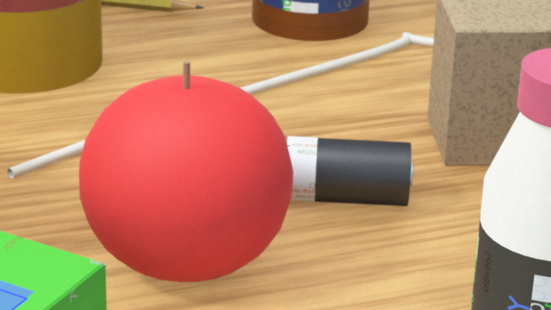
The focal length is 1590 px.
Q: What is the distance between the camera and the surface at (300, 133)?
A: 705mm
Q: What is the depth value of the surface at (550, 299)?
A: 467mm
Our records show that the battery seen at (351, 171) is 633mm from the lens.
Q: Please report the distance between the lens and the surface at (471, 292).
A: 590mm
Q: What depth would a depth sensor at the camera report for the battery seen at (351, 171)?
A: 633mm
